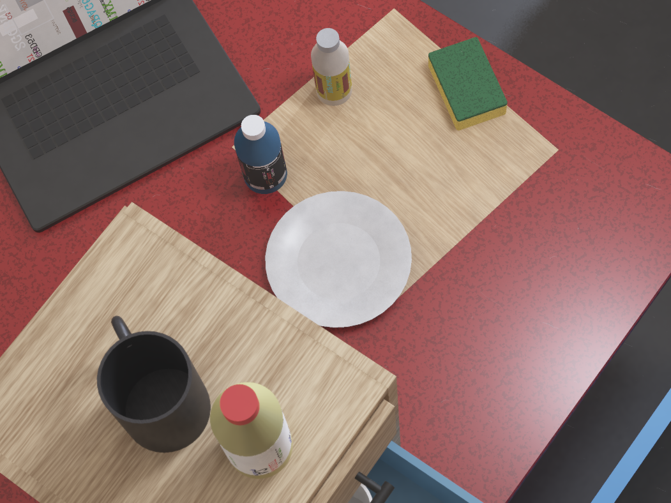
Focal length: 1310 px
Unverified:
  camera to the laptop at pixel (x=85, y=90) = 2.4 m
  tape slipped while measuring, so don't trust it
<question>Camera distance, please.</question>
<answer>1.85 m</answer>
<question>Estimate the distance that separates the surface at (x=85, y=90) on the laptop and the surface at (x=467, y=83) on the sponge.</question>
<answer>0.54 m</answer>
